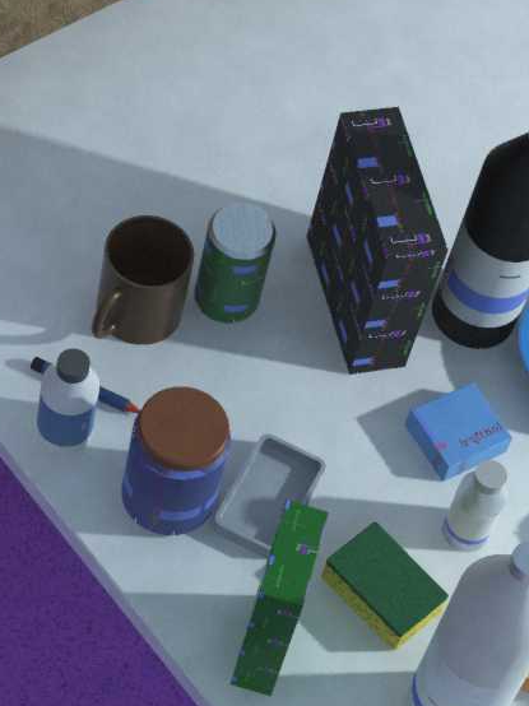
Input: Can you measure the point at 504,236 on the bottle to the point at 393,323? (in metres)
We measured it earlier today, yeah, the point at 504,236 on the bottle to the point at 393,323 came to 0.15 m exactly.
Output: 0.15 m
